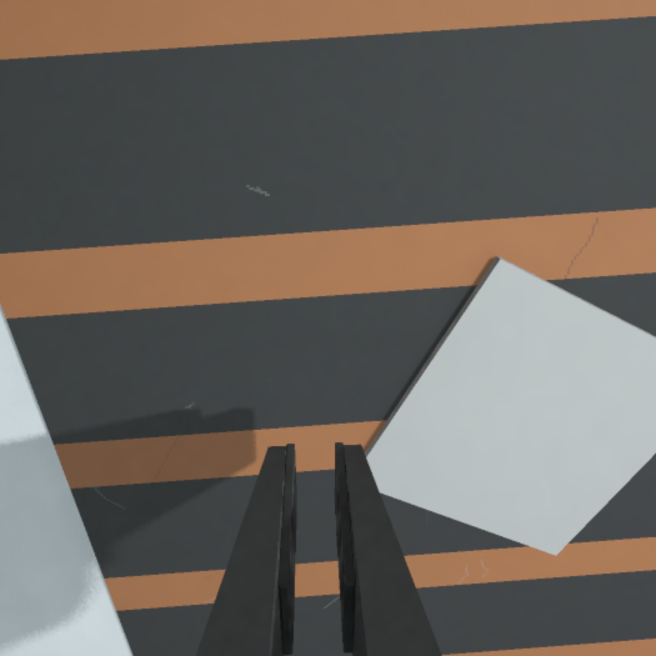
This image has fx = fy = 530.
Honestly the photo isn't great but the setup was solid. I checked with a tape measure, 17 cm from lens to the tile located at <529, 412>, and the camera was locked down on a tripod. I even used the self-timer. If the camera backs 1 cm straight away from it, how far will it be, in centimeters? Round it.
18 cm
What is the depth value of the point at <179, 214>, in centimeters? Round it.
14 cm
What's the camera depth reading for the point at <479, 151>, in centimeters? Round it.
14 cm
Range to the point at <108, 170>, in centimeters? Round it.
13 cm
